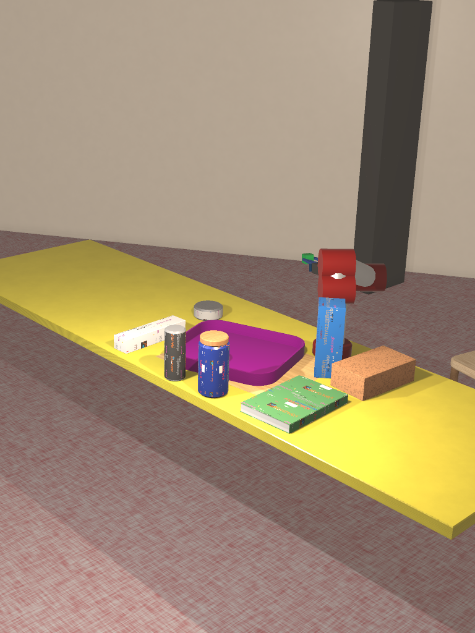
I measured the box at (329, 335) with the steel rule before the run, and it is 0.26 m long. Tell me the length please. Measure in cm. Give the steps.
True size = 26.0 cm (from the question)
So the length is 26.0 cm.
